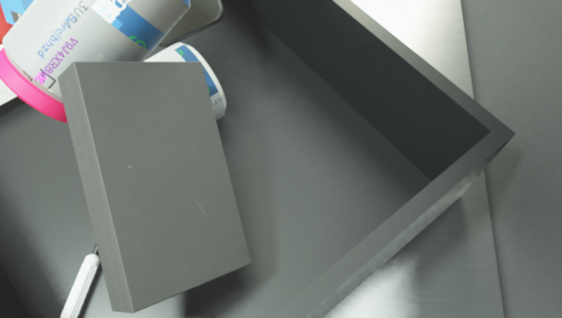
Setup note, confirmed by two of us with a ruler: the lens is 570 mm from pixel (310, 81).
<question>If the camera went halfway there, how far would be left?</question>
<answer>285 mm</answer>
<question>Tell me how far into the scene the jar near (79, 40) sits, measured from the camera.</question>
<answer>357 mm</answer>
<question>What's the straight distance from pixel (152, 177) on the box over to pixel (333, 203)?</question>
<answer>209 mm</answer>
